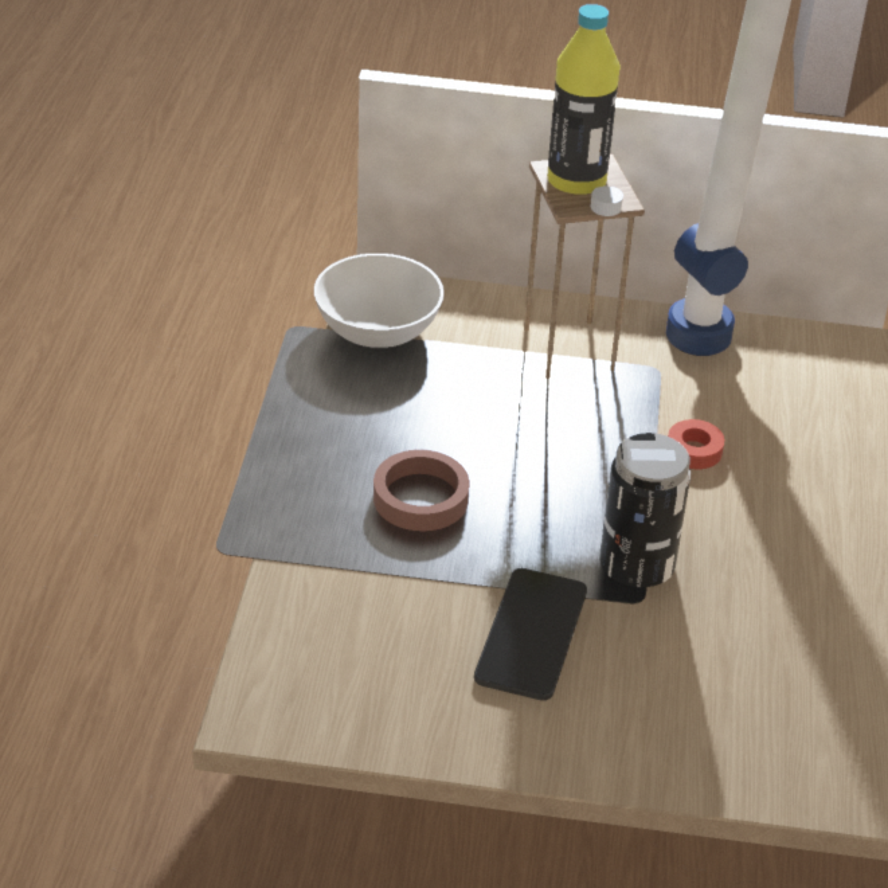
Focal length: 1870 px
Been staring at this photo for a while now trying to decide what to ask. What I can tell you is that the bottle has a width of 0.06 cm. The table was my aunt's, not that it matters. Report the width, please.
Roughly 0.06 m. The 0.06 cm figure must have the wrong number or unit.
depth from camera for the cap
Roughly 1.96 m
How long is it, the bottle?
Roughly 0.2 m
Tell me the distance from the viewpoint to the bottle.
Roughly 1.93 m
